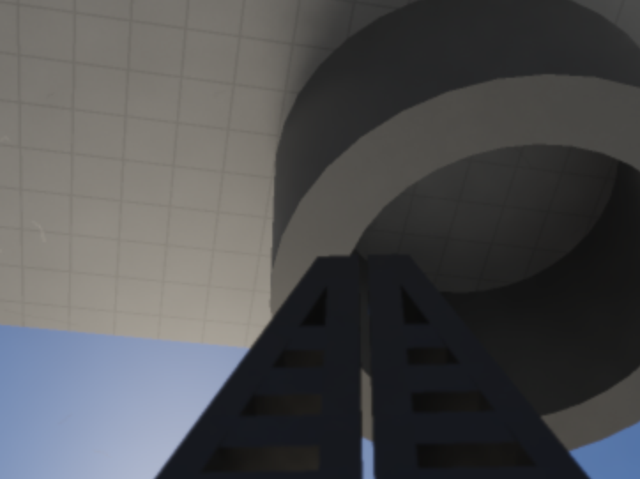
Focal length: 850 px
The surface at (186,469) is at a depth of 67 mm.
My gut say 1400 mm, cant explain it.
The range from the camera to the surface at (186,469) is 67 mm.
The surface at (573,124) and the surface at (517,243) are 80 mm apart.
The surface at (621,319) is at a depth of 207 mm.
